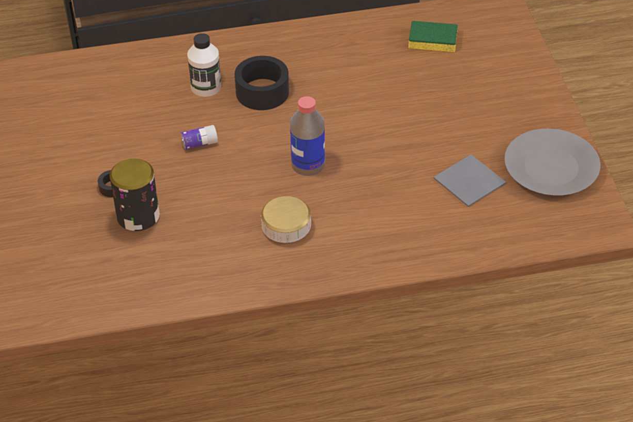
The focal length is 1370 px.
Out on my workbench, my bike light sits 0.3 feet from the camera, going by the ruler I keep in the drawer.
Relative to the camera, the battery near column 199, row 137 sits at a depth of 8.1 feet.
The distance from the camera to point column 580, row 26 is 12.2 feet.
